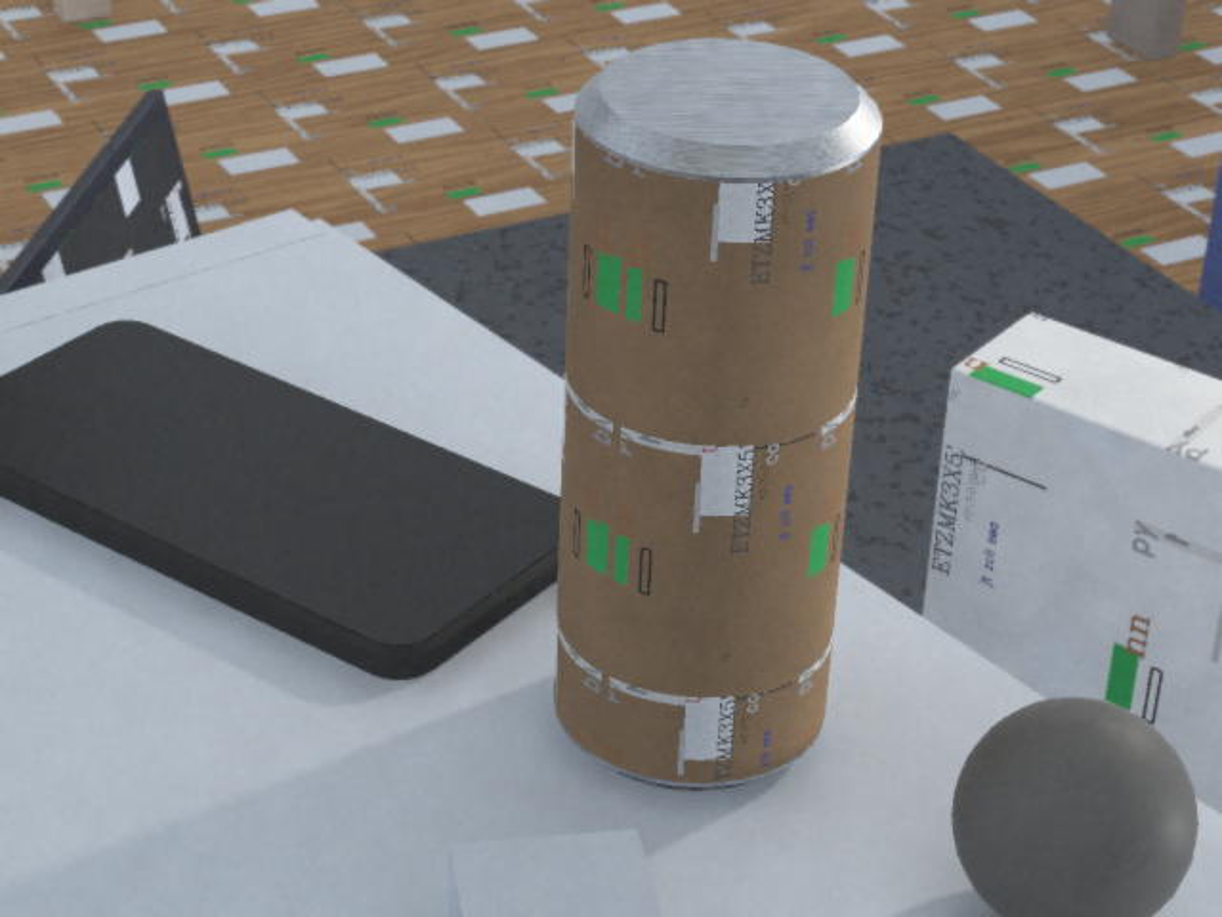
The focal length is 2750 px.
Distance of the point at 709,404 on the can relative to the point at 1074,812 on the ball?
About 9.3 cm
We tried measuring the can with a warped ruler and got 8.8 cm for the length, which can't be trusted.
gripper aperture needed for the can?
About 5.2 cm
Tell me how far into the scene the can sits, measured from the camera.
About 47.3 cm
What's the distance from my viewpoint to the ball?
About 46.4 cm
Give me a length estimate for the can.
About 14 cm
